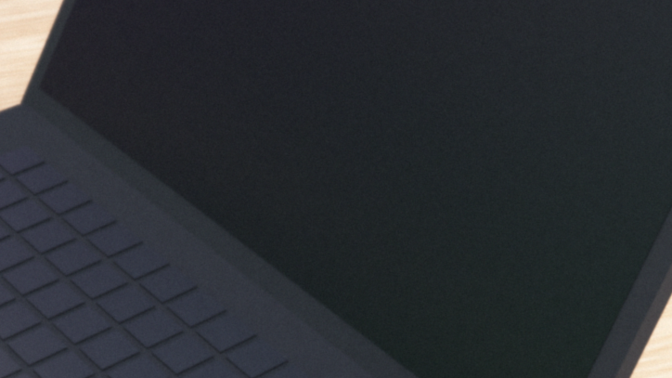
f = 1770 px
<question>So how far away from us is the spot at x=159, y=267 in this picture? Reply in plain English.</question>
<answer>Somewhere near 67.8 centimeters.</answer>
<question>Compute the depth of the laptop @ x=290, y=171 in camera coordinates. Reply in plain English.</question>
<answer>That's 66.5 centimeters.</answer>
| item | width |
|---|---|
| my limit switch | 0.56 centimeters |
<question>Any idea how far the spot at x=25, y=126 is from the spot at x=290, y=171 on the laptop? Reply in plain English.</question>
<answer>About 15.8 centimeters.</answer>
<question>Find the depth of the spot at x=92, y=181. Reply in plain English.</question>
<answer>Close to 73.1 centimeters.</answer>
